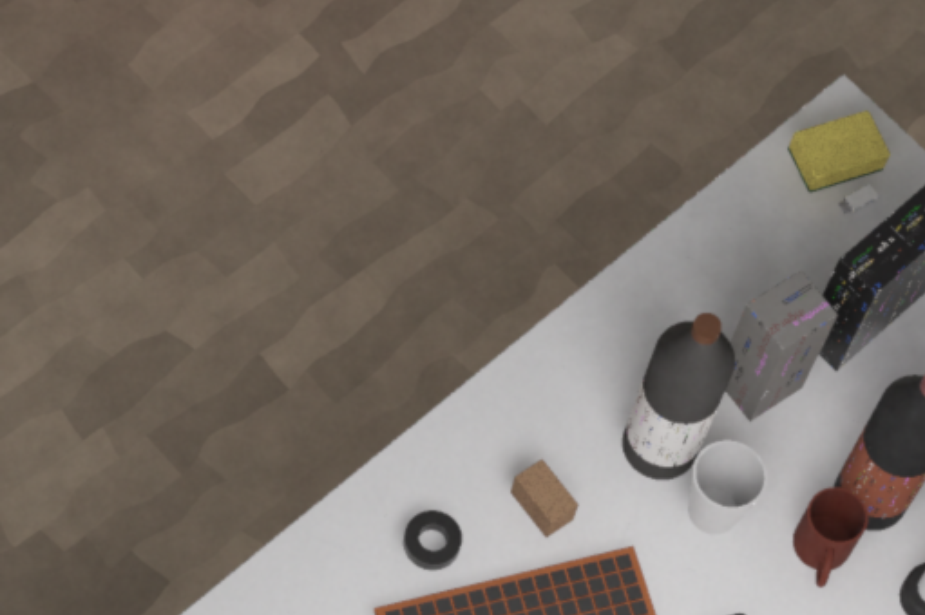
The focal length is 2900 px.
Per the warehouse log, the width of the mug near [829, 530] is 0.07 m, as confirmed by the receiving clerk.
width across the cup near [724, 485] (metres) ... 0.11
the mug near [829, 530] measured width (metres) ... 0.07
